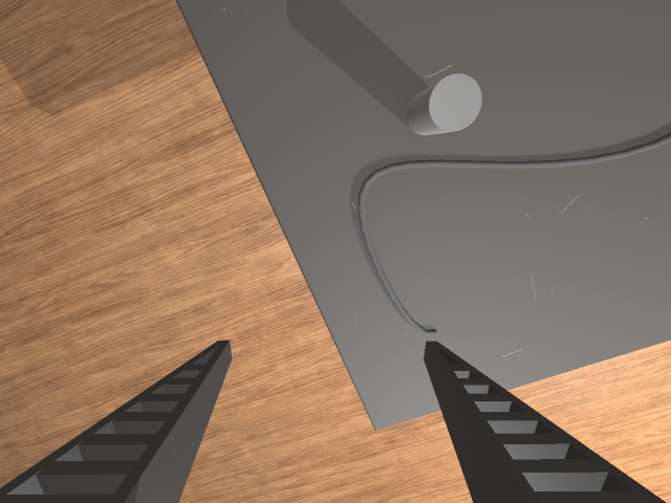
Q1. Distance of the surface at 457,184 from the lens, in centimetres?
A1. 29.9 centimeters

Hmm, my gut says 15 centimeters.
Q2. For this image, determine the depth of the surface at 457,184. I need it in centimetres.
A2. 29.9 centimeters

